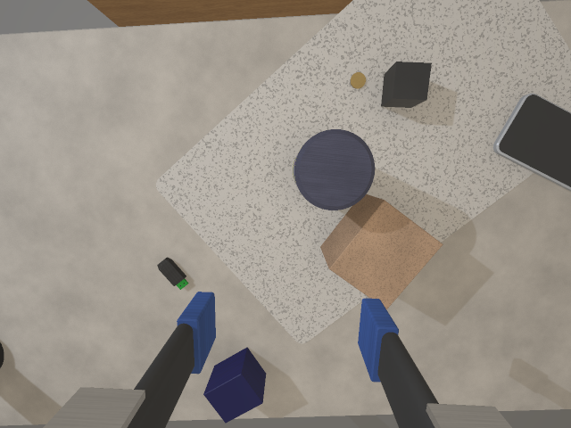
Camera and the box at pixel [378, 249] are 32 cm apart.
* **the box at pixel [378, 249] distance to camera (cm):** 32
